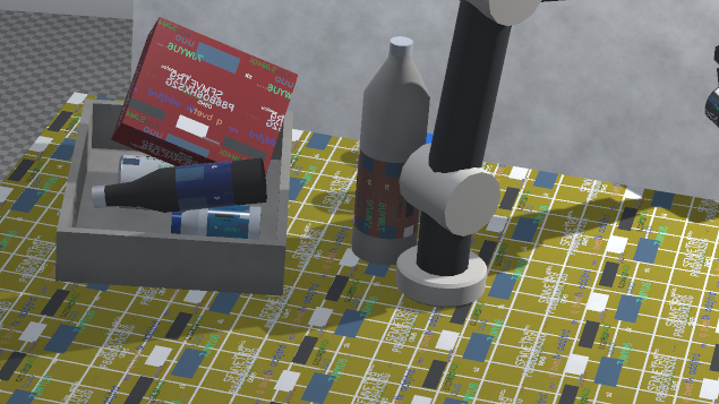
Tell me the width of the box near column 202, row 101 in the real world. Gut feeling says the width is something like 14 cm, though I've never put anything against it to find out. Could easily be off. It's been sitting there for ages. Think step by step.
Depth ≈ 363.9 cm
Edges: (133, 79), (278, 130)
Size in pixels = √((278 − 133)² + (130 − 79)²) = 154 px
Focal length ≈ 2680 px
Real size = depth × size in pixels ÷ focal length = 363.9 × 154 ÷ 2680 = 20.9 cm
